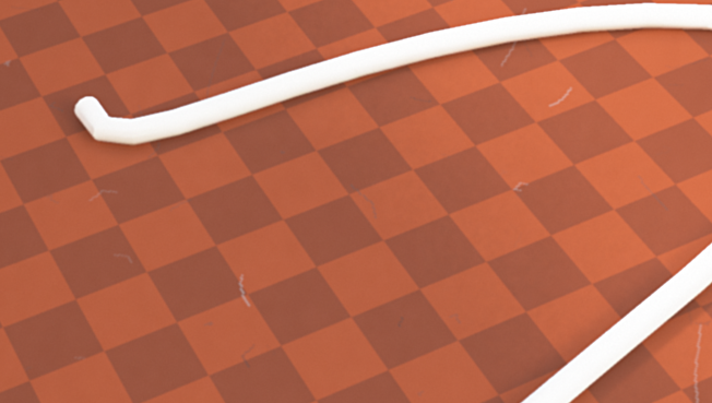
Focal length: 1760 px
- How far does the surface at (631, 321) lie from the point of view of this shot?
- 37.1 cm
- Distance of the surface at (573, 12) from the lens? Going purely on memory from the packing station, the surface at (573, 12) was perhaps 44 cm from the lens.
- 44.5 cm
